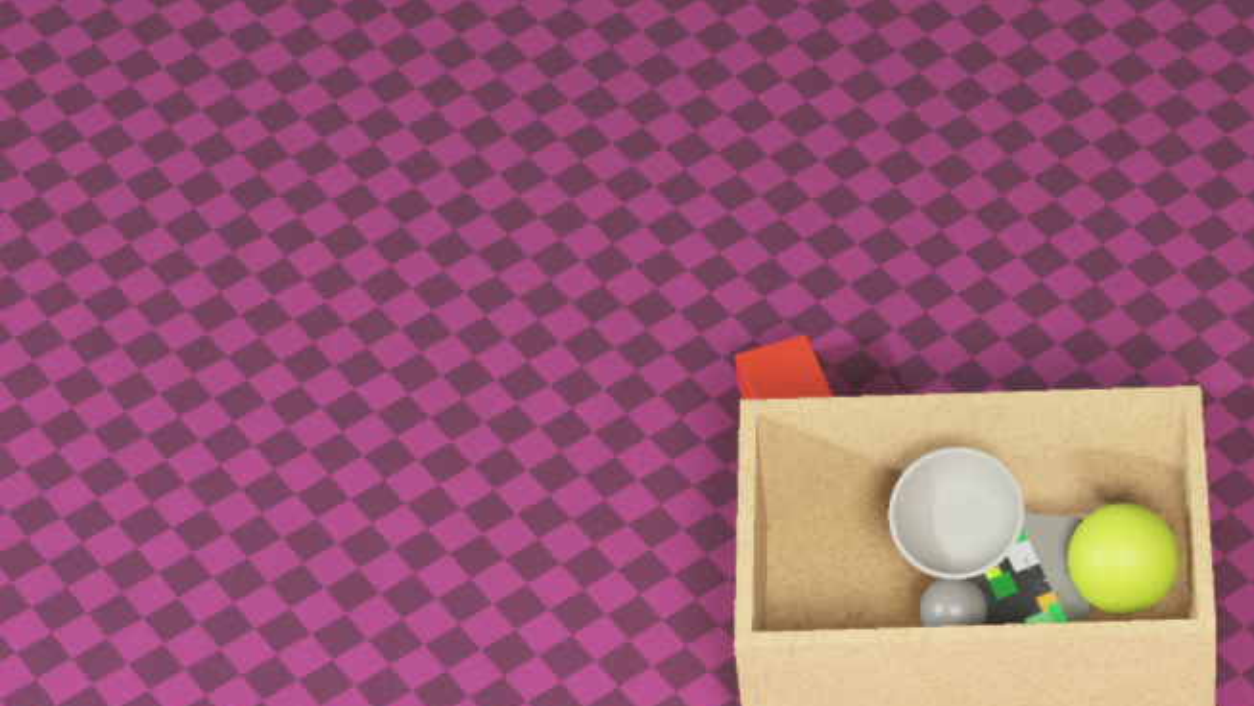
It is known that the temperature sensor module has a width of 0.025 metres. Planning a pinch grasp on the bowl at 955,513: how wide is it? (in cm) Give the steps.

Depth ~ 288.8 cm
Edge pixels: (890, 513), (1022, 513)
Apparent span = 1022 - 890 = 132 px
Focal length ~ 4500 px
Actual span = depth * apparent span / focal length = 288.8 * 132 / 4500 = 8.5 cm
